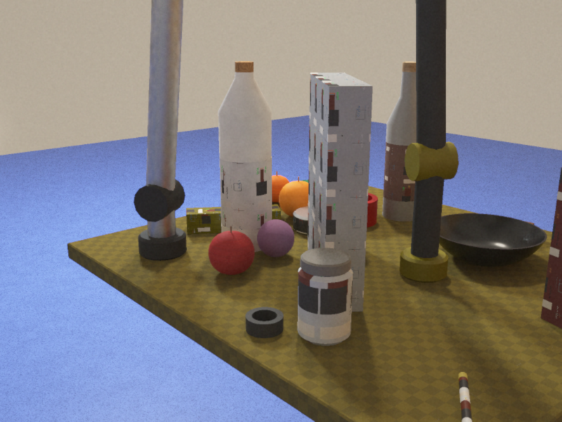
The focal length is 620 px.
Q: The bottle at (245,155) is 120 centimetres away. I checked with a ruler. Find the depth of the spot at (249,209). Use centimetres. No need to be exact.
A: 123 centimetres
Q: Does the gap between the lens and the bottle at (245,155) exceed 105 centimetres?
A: yes
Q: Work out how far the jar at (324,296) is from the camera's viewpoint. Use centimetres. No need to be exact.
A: 86 centimetres
